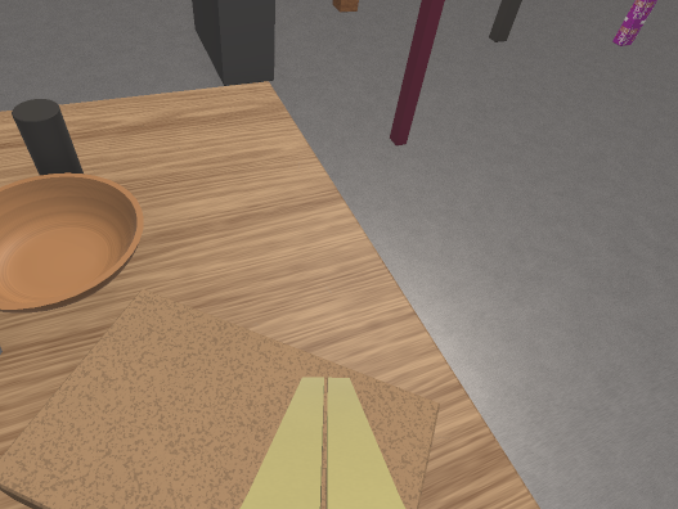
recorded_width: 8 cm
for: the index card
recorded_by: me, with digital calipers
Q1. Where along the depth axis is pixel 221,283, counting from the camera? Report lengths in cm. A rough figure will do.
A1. 24 cm

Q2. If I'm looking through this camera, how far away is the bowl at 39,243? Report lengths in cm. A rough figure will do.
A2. 23 cm

